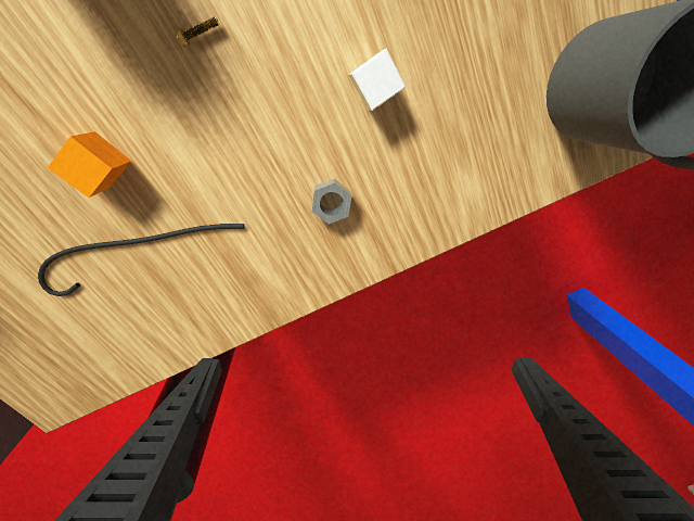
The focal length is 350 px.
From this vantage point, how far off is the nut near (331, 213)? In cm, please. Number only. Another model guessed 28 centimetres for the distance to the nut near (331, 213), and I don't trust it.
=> 31.2
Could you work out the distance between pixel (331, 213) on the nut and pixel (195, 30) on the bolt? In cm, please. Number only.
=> 16.5
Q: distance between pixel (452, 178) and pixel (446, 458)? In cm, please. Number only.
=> 193.6
